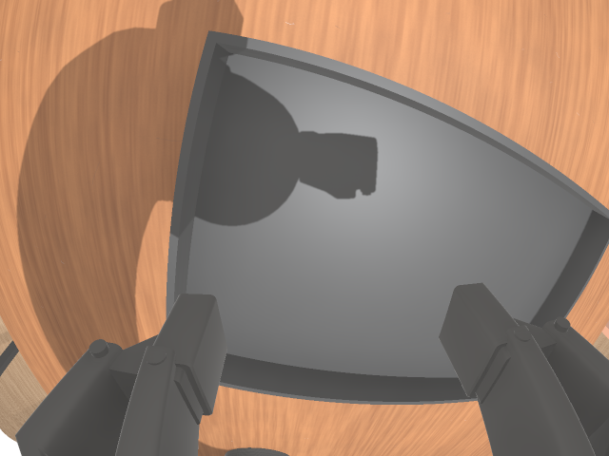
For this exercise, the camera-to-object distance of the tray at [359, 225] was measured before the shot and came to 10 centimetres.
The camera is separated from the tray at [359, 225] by 10 centimetres.
